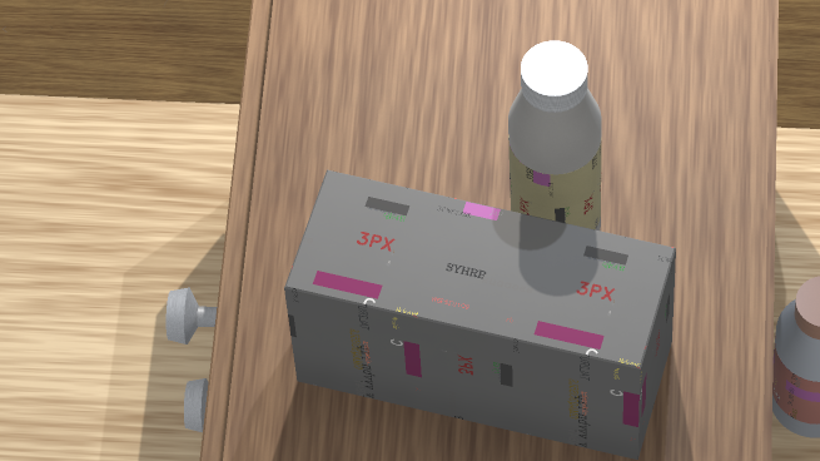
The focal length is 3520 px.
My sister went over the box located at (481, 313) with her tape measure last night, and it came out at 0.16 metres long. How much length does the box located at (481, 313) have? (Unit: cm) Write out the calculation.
Actual size ≈ 16.0 cm (given)
Answer: 16.0 cm
